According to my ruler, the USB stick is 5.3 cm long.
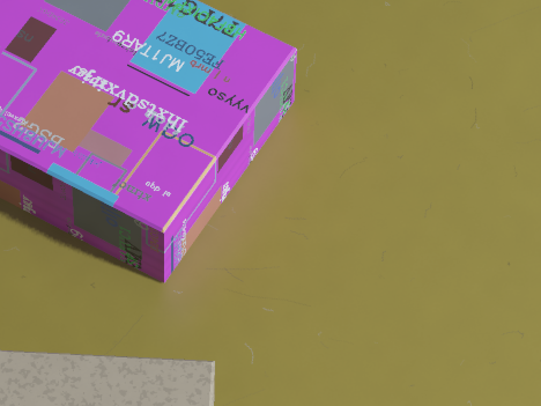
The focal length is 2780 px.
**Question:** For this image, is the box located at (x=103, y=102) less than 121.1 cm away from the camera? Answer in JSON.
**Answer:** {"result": true}

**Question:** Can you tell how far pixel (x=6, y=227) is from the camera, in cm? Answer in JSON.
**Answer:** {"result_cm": 80.5}

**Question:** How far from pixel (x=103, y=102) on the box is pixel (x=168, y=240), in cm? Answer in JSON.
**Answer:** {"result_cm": 4.6}

